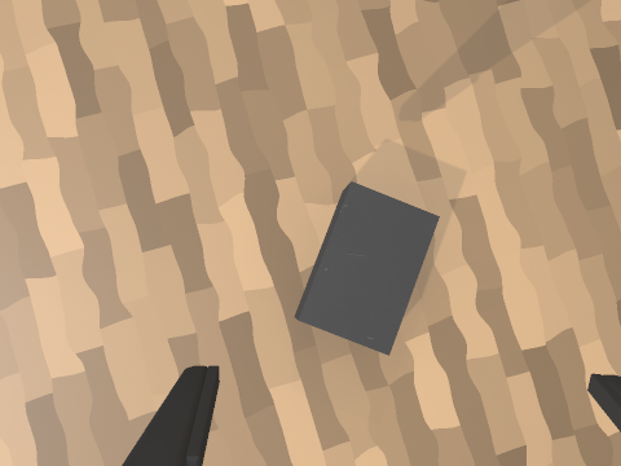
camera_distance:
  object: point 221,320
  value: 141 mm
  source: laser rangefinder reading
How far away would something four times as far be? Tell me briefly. It works out to 564 mm.
